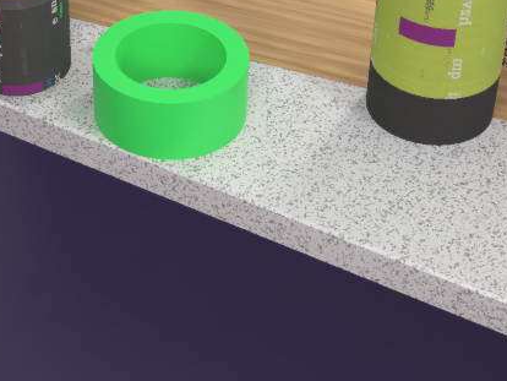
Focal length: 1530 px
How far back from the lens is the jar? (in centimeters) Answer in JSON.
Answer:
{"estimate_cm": 103.2}
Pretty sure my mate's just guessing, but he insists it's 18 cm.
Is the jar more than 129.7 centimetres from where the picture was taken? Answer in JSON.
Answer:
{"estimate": false}
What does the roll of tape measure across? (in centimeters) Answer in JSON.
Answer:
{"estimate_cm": 10.3}
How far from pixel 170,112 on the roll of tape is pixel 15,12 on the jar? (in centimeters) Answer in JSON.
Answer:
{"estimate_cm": 12.7}
